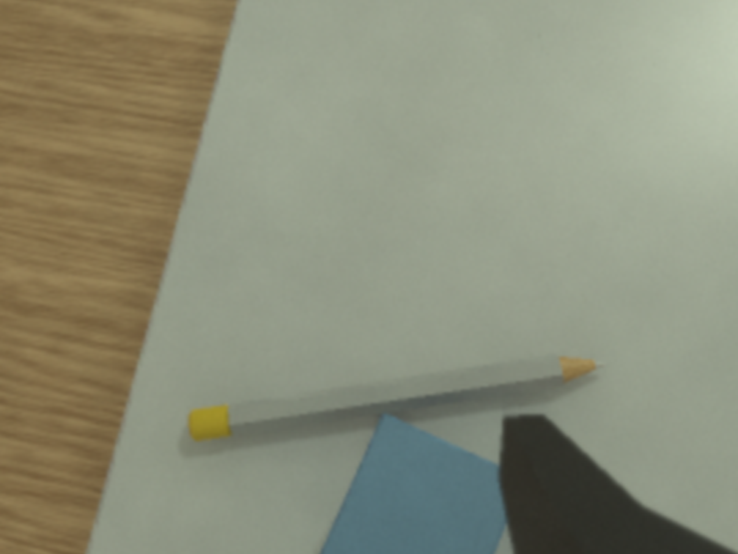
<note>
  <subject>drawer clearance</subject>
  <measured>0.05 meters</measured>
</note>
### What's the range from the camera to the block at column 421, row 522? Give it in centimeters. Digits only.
26

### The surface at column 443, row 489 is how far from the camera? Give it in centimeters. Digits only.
26.2

